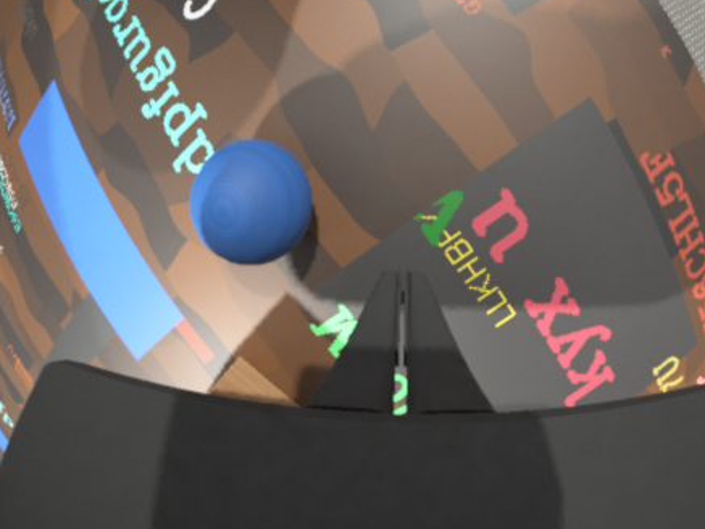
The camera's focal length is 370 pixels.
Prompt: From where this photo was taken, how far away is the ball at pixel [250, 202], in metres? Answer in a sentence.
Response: The depth is 0.081 m.

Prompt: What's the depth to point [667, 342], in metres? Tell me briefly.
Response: Roughly 0.106 m.

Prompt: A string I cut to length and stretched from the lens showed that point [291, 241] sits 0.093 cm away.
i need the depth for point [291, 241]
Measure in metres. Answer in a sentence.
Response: About 0.093 m, going by the photo. Is 0.093 cm a typo?

